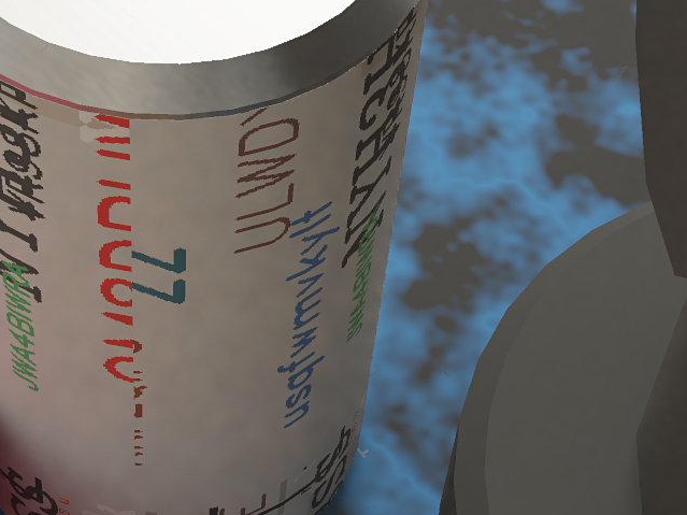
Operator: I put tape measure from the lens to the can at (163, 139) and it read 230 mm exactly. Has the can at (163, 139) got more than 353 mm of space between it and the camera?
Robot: nope
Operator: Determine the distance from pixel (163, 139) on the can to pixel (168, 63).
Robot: 9 mm
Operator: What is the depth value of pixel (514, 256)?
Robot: 366 mm
